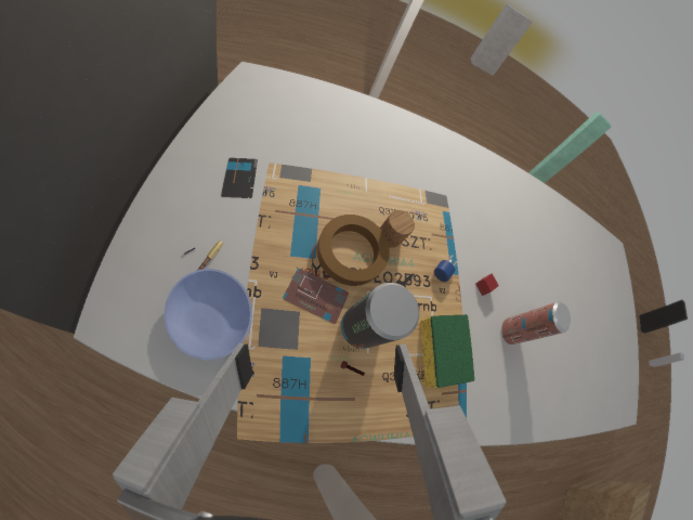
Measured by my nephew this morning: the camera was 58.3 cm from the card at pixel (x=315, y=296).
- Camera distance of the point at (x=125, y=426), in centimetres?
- About 100 cm.
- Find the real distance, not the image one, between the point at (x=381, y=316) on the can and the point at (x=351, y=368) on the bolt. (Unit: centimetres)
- About 17.4 cm.
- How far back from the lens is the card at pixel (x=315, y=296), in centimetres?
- 58.3 cm.
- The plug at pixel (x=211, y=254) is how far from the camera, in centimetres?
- About 54.4 cm.
